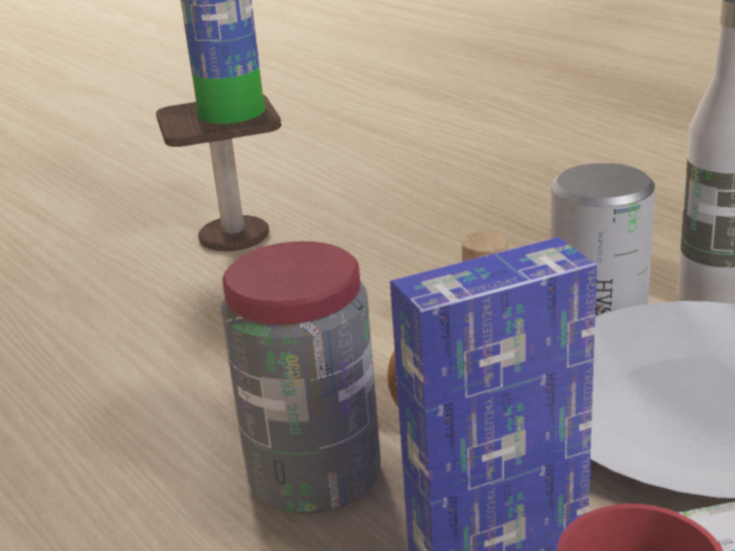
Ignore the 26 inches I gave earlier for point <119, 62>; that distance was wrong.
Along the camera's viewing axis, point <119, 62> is 62.5 inches out.
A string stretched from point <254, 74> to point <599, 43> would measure 27.8 inches.
